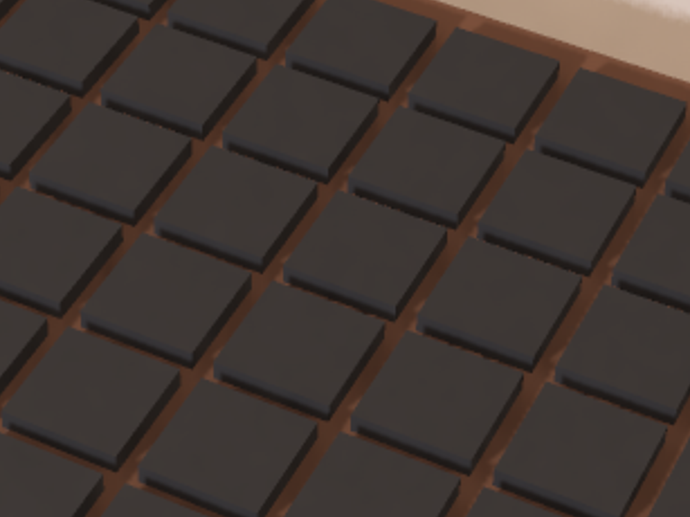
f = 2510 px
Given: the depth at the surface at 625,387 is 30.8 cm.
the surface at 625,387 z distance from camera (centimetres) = 30.8
